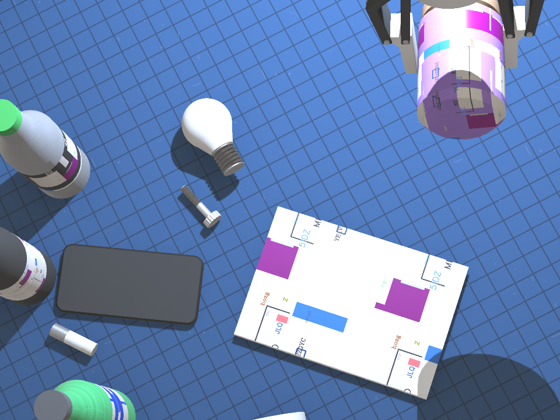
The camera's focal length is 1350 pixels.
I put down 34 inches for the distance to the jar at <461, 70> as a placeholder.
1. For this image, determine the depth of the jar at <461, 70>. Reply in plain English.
Measured from the camera, the jar at <461, 70> is 41.8 inches away.
